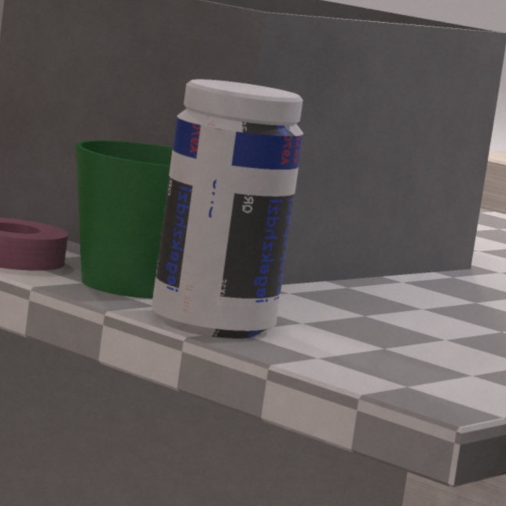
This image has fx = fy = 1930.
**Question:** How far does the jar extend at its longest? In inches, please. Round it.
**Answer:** 5

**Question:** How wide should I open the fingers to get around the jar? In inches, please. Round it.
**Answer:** 3

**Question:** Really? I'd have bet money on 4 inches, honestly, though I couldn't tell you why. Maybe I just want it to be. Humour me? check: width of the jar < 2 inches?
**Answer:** no

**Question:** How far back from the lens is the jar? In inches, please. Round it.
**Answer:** 41

